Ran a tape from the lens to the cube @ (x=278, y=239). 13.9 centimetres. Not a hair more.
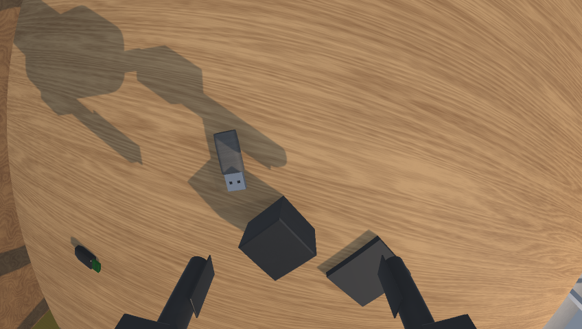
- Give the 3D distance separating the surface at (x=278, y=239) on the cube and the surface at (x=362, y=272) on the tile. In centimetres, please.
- 7.9 centimetres
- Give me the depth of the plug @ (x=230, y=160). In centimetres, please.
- 15.3 centimetres
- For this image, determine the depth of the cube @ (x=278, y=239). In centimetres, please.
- 13.9 centimetres
